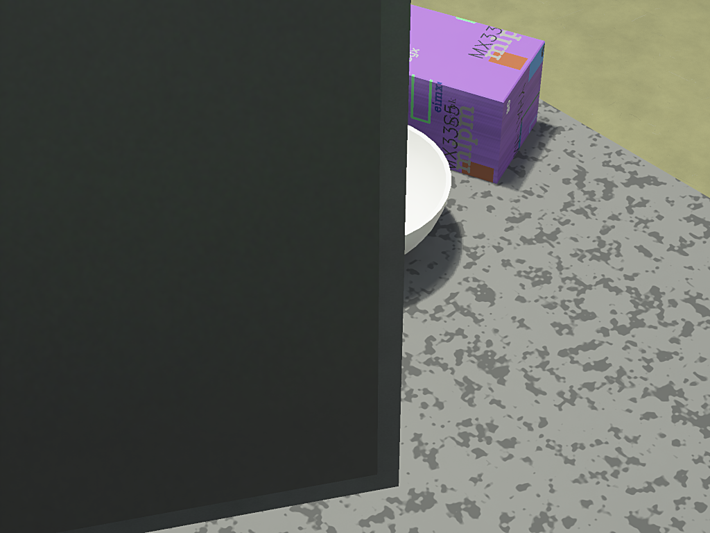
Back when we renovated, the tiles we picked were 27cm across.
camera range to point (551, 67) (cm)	214.7
